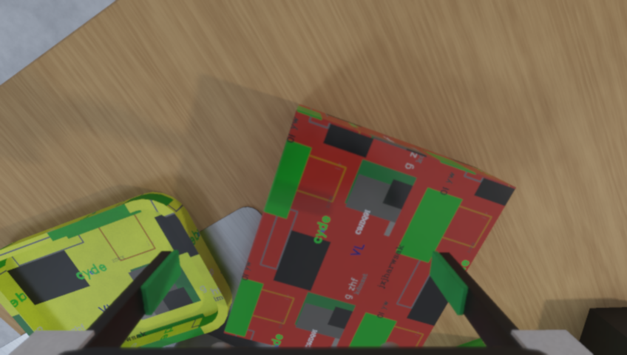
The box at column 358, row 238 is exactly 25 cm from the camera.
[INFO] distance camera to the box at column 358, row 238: 25 cm.
